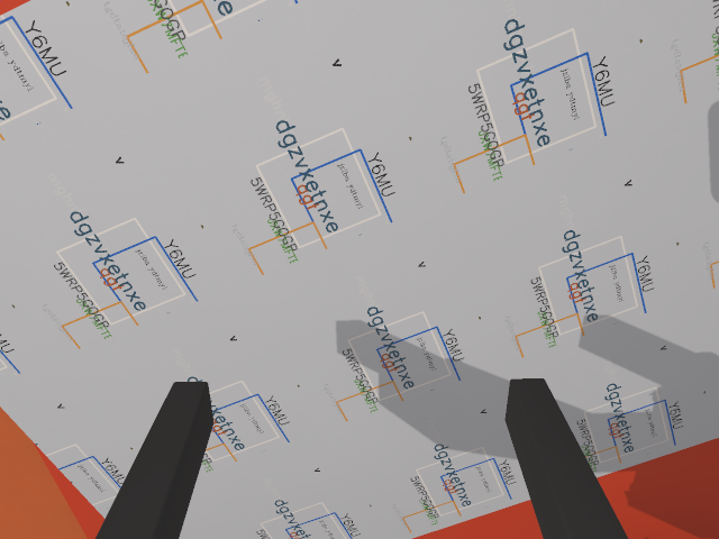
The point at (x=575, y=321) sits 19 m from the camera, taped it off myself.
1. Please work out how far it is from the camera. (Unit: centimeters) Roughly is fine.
About 19 cm, going by the photo. Is 19 m a typo?
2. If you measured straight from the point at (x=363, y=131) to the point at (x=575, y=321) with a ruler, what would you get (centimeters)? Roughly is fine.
9 cm.
